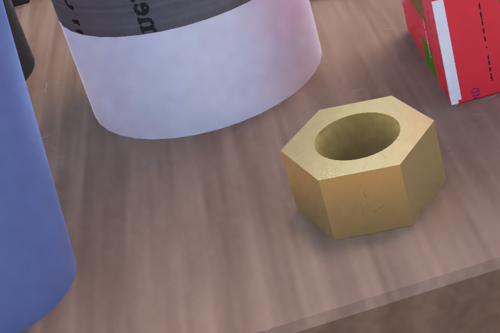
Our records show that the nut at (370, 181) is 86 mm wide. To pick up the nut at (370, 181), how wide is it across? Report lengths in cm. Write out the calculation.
Actual size = 8.6 cm, as given
There's nothing to calculate: the width is 8.6 cm.
